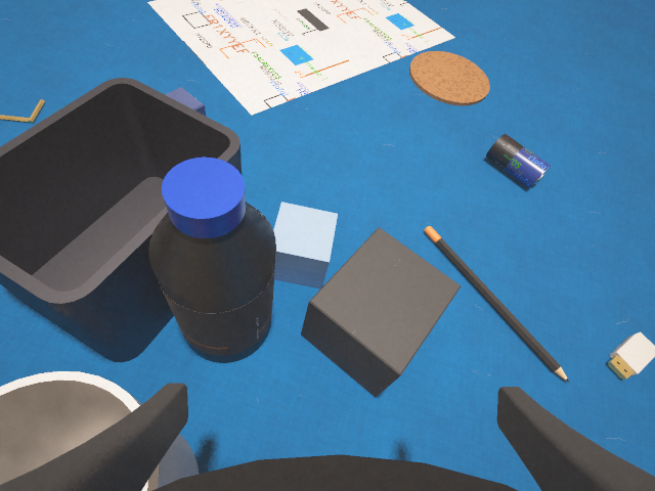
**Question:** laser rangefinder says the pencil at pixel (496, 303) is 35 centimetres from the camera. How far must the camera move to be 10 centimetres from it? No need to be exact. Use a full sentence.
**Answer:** It works out to 25 centimetres.

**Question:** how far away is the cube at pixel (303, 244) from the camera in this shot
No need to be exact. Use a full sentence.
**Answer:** The cube at pixel (303, 244) sits 31 centimetres from the camera.

